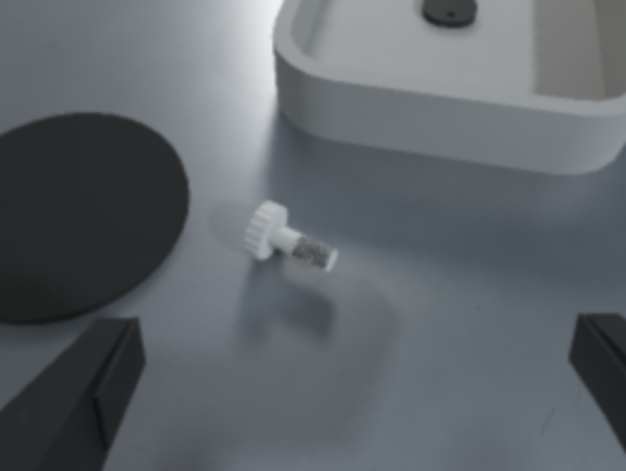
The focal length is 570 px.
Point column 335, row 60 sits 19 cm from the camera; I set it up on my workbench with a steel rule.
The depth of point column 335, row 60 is 19 cm.
